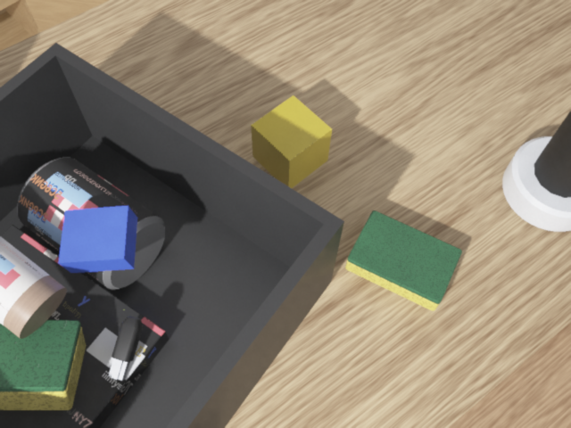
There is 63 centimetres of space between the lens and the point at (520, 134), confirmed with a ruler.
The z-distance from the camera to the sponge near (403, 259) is 53.2 centimetres.
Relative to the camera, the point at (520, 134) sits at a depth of 63 centimetres.
